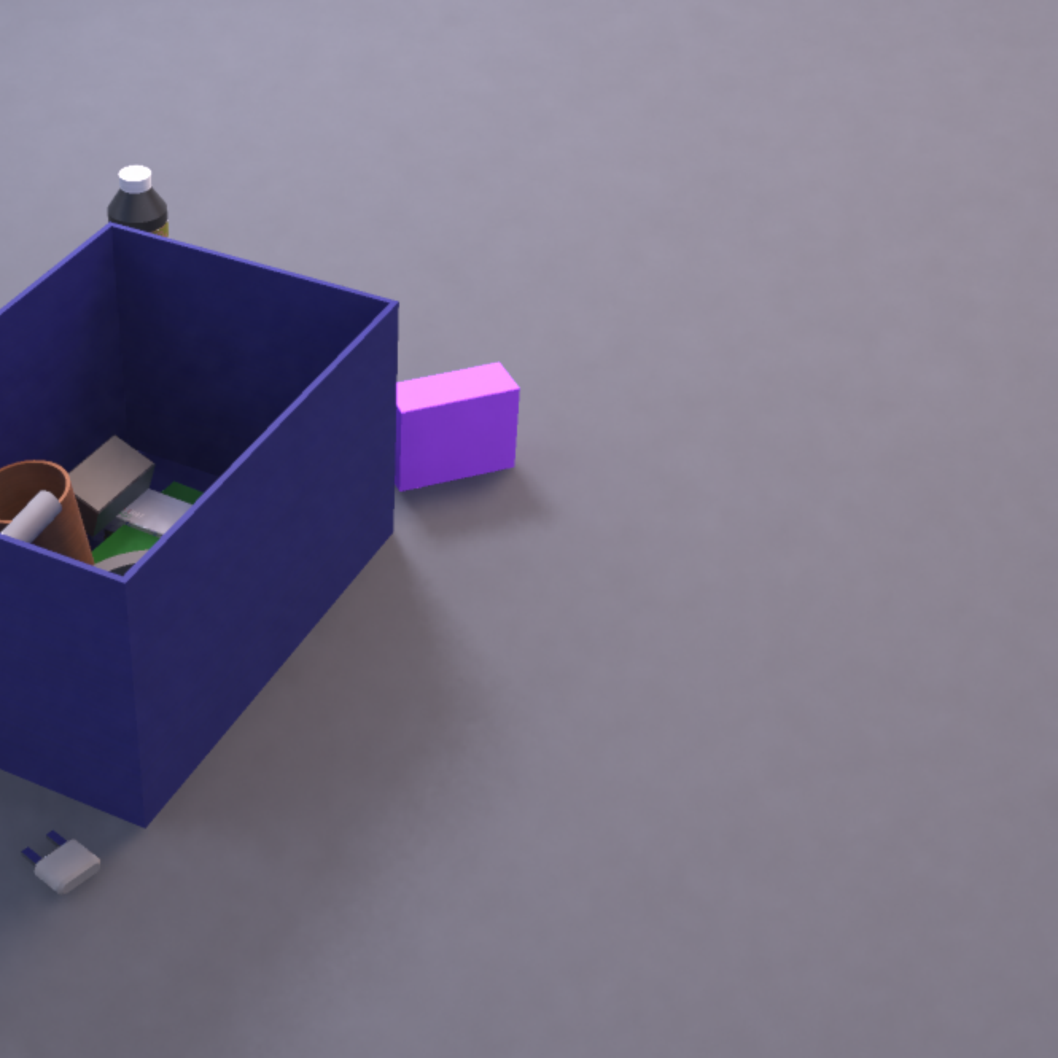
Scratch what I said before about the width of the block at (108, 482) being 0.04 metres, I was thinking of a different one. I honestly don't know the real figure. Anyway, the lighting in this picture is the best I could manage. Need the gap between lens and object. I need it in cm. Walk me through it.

True size ≈ 4.9 cm
Opposite edges: (86, 459), (126, 505)
Size in the image = √((126 − 86)² + (505 − 459)²) = 61 px
Focal length ≈ 2020 px
Depth = focal length × true size / size in the image = 2020 × 4.9 / 61 = 162.3 cm
